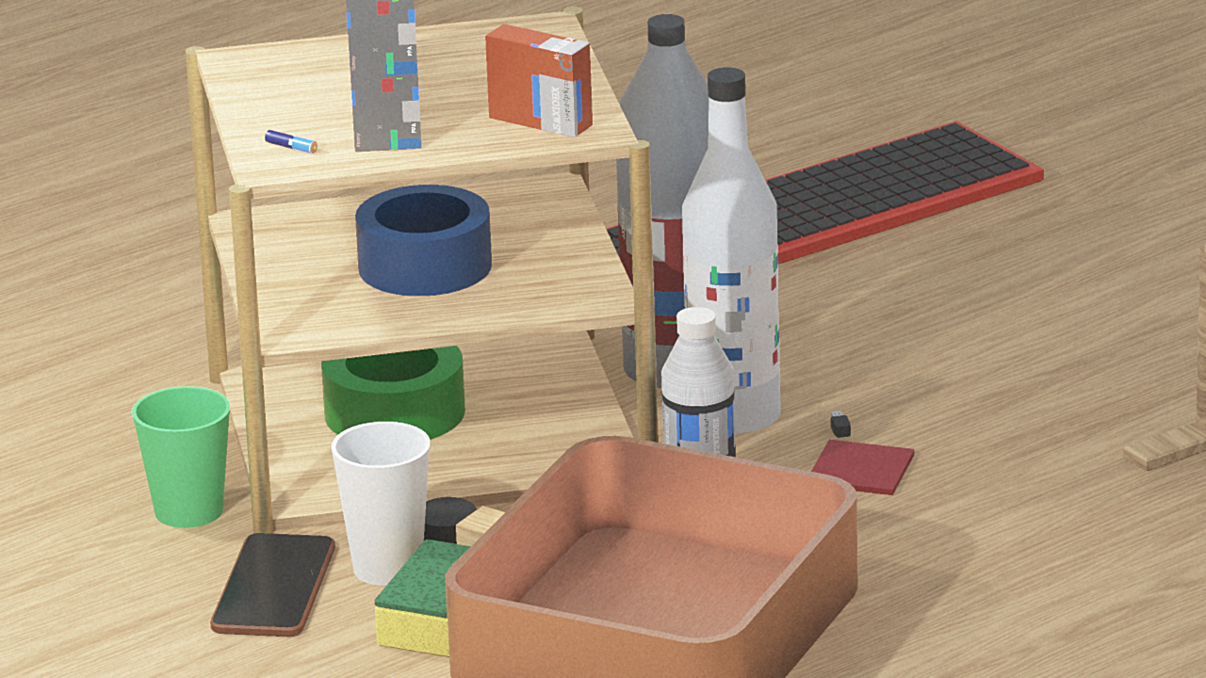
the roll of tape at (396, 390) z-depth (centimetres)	421
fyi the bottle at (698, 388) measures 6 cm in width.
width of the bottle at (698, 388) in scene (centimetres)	6
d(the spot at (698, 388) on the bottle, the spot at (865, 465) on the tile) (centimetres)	19
